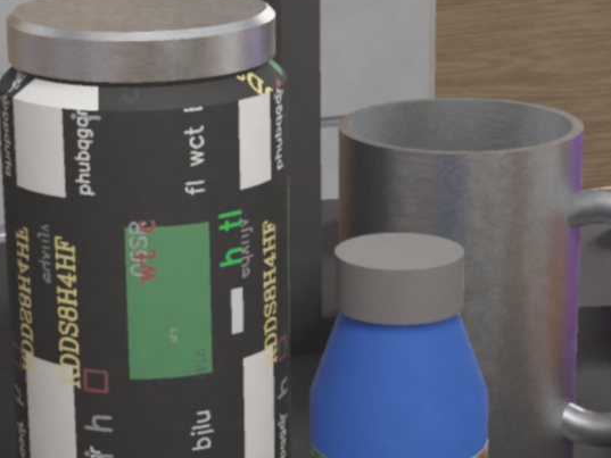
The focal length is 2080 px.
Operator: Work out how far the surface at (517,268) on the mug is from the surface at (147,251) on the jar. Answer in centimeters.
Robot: approximately 10.5 cm
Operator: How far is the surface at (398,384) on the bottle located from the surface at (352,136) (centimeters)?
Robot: approximately 13.4 cm
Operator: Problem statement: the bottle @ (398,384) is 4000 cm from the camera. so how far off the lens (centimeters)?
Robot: About 47.2 cm, going by the photo. Is 4000 cm a typo?
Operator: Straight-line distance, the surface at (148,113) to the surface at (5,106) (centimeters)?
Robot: approximately 4.7 cm
